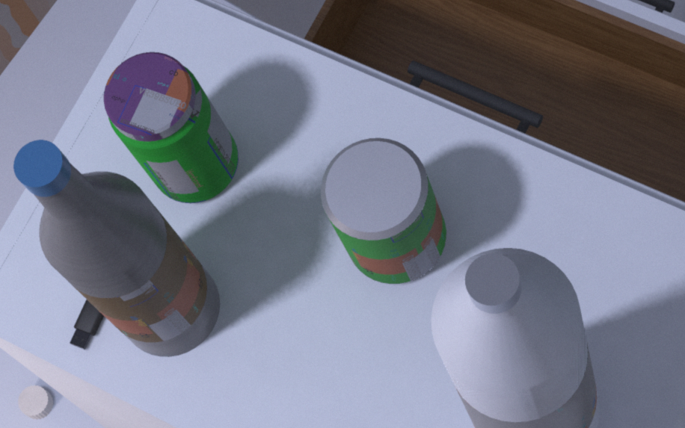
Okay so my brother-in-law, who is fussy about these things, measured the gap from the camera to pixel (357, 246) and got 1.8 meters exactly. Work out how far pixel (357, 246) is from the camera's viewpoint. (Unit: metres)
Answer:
1.8
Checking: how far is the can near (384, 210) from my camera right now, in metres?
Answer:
1.77
